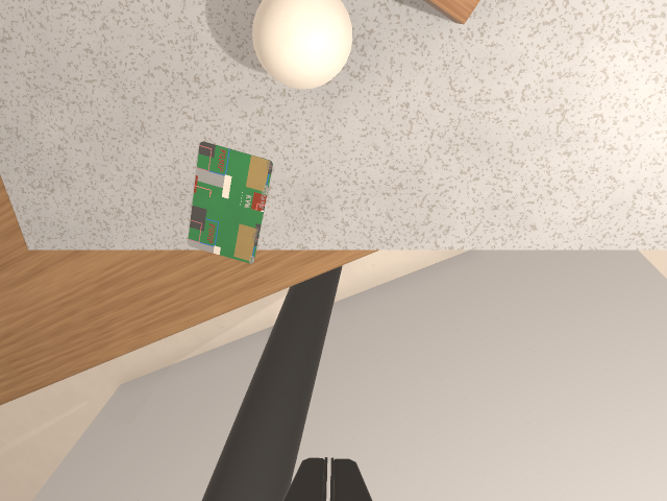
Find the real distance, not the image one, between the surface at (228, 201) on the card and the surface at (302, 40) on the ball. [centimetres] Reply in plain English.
Somewhere around 14.4cm.

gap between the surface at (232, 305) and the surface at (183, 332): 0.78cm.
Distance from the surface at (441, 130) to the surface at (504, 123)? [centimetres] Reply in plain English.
Just about 4cm.

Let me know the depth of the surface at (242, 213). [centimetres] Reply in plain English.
35.8cm or so.

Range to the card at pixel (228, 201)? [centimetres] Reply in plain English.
About 35.5cm.

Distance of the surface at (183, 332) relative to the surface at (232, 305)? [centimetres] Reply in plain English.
0.78cm can't be right. It looks like about 93.6cm.

